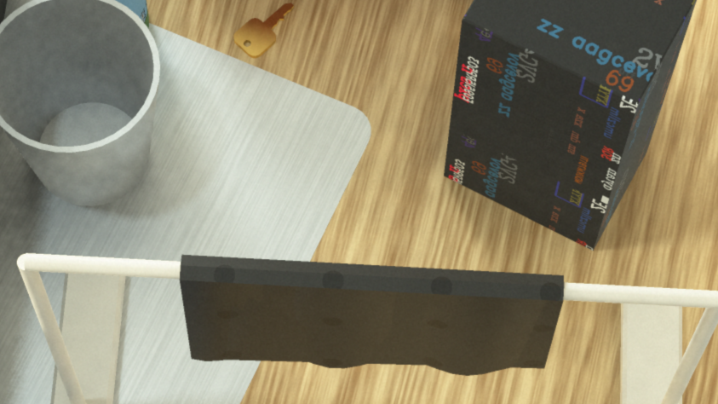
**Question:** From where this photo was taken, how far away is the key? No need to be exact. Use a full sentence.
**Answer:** The distance between the lens and the key is 115 centimetres.

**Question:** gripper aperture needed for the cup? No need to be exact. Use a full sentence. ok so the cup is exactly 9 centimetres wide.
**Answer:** Measured across, the cup comes to 9 centimetres.

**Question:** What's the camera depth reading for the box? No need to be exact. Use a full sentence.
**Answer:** Along the camera's viewing axis, the box is 100 centimetres out.

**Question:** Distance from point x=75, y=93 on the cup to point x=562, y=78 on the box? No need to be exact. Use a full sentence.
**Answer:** The vector from point x=562, y=78 on the box to point x=75, y=93 on the cup has a length of 30 centimetres.

